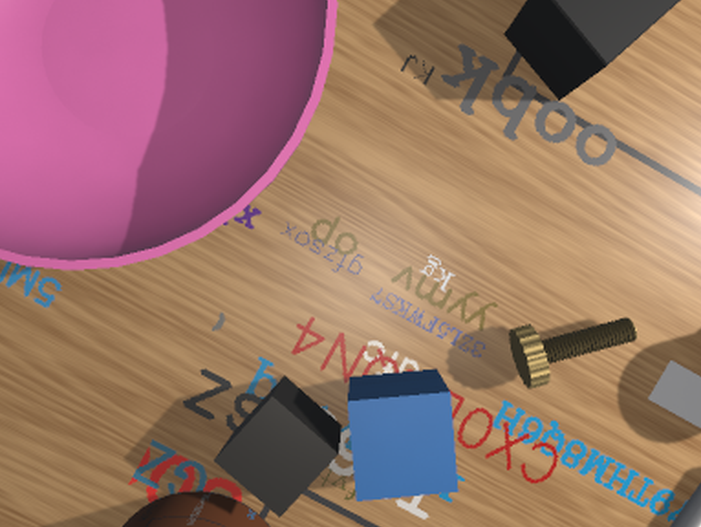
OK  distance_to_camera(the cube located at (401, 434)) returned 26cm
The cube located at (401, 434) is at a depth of 26cm.
